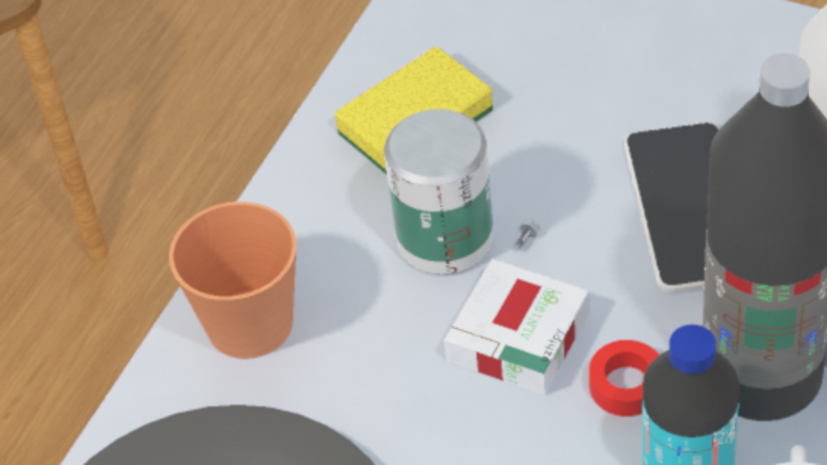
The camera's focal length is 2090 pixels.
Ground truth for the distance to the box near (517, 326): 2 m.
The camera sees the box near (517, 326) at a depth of 2 m.
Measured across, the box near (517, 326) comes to 0.11 m.
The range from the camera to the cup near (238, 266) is 2.05 m.
